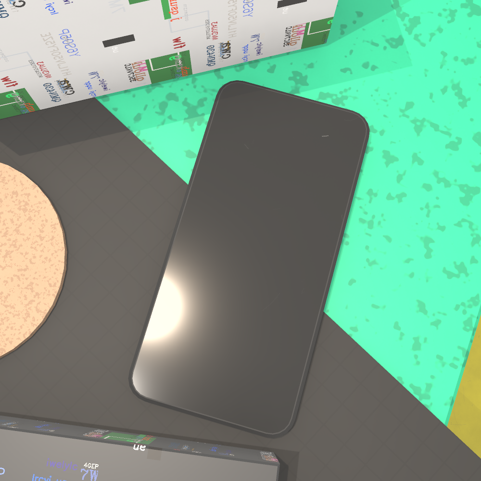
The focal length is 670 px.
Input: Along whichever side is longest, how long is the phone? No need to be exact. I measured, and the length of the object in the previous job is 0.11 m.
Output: About 0.15 m.
